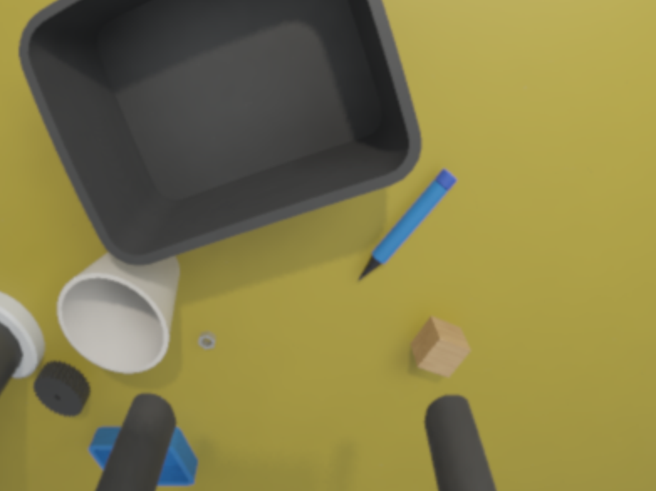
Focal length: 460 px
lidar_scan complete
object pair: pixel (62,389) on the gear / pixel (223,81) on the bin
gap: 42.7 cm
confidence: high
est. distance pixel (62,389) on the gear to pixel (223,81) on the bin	42.7 cm
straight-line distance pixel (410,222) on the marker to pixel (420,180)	4.2 cm
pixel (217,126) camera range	39.5 cm
